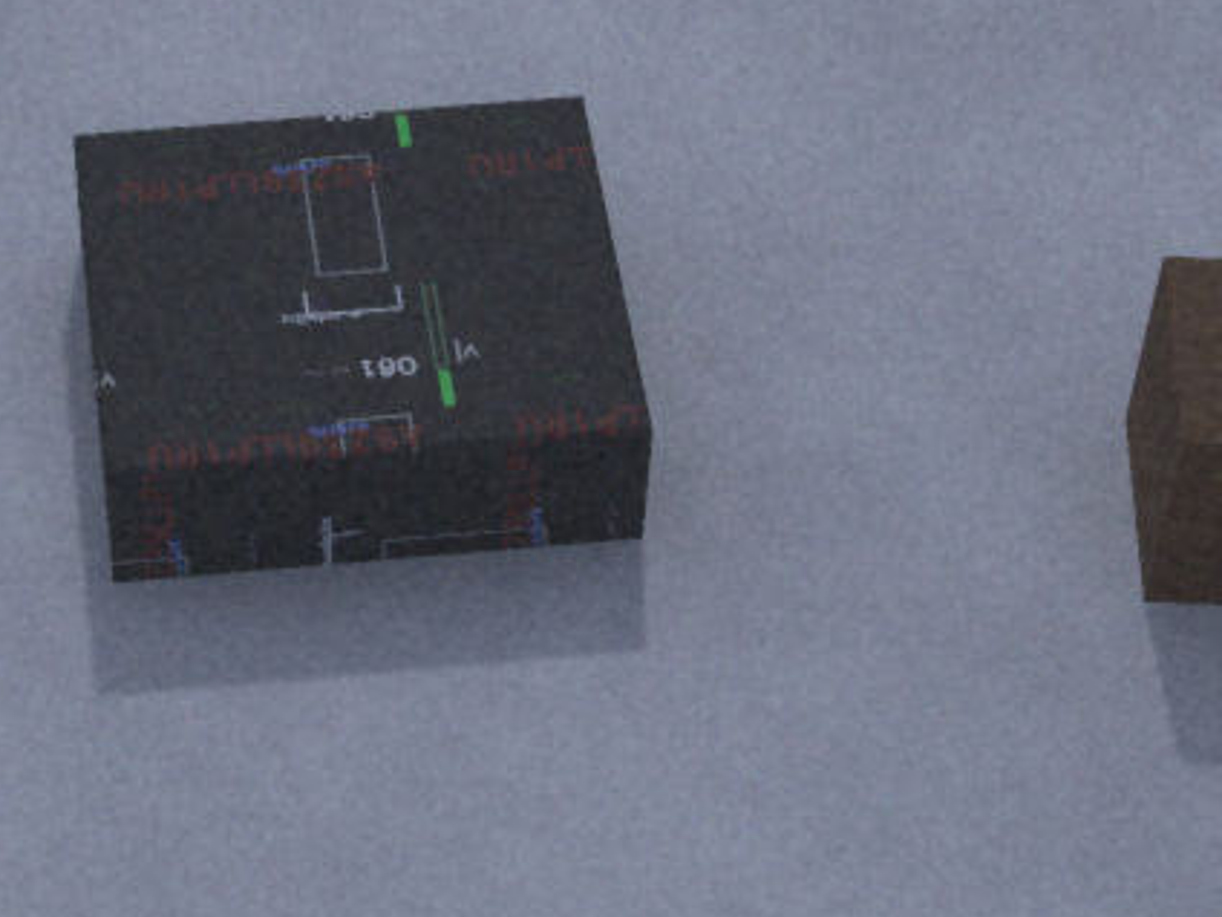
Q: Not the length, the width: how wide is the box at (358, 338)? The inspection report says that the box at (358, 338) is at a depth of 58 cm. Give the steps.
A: Depth ≈ 58.0 cm (as stated)
Edges: (93, 359), (627, 314)
Apparent size = √((627 - 93)² + (359 - 314)²) = 536 px
Focal length ≈ 3960 px
True size = depth × apparent size / focal length = 58.0 × 536 / 3960 = 7.9 cm
